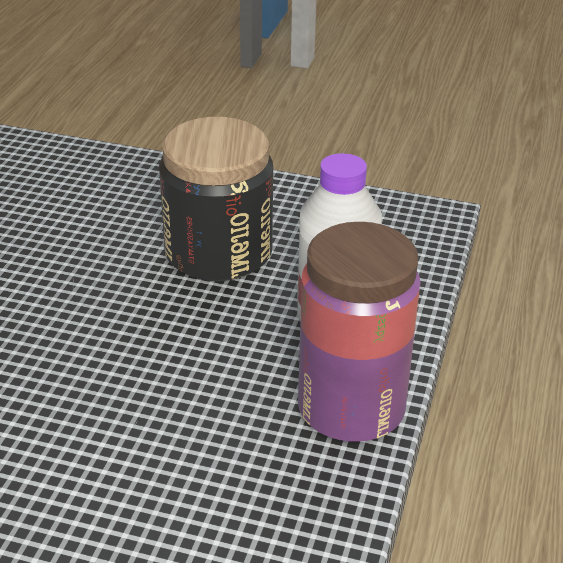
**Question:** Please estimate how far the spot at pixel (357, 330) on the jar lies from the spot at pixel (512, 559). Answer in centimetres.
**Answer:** That's roughly 110.7 centimetres.

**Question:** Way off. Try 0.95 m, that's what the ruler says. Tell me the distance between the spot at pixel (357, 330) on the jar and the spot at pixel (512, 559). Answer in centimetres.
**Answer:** Straight line: 95 centimetres.

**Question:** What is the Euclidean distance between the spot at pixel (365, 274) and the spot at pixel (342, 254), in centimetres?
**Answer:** 2 centimetres

